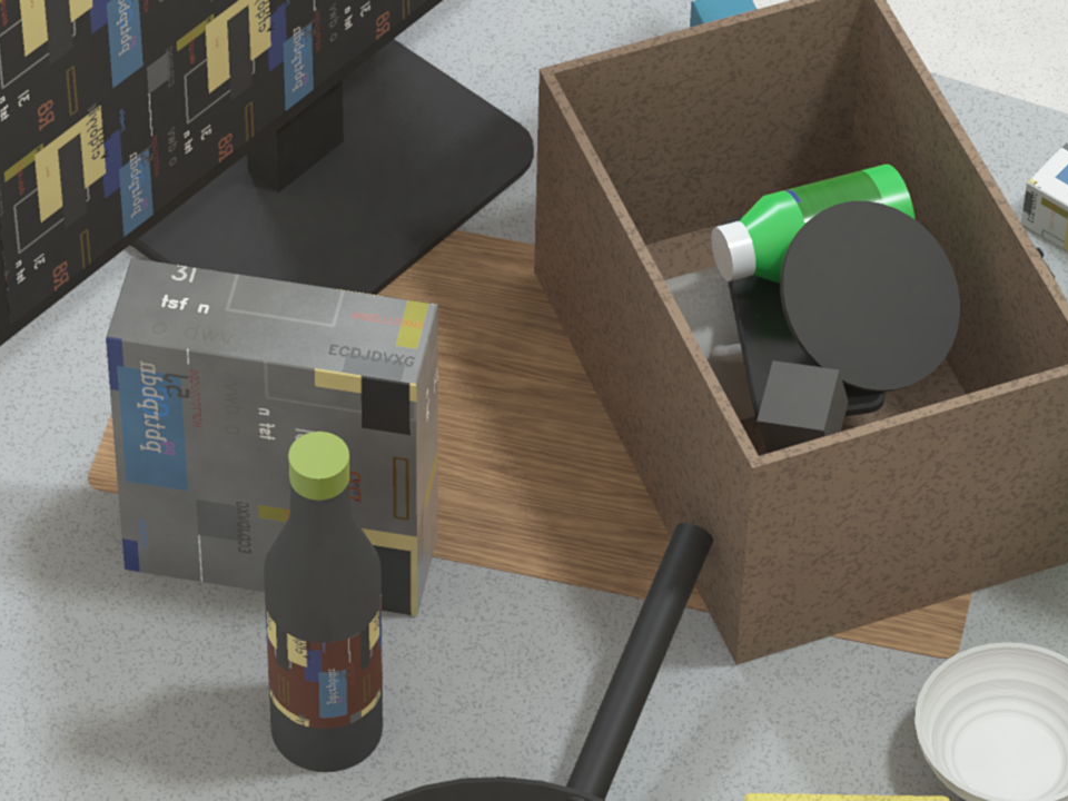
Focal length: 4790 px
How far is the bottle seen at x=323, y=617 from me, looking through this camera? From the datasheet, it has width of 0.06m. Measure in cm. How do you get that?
Physical size = 6.0 cm (given)
Edge pixels: (265, 602), (381, 600)
Size in pixels = √((381 - 265)² + (602 - 600)²) = 116 px
Depth = focal length × physical size / size in pixels = 4790 × 6.0 / 116 = 247.8 cm
